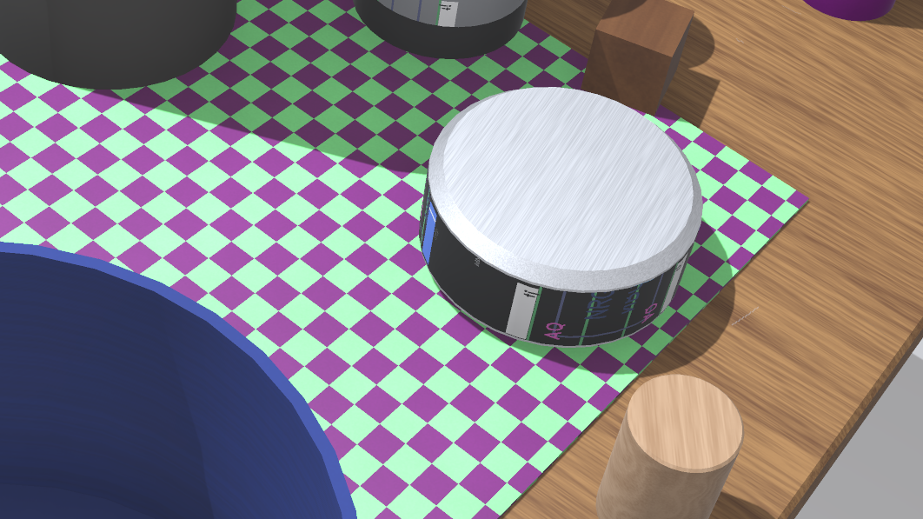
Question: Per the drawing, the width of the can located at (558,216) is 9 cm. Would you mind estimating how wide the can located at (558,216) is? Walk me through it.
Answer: Real size: about 9.0 cm (your figure)
Answer: 9.0 cm
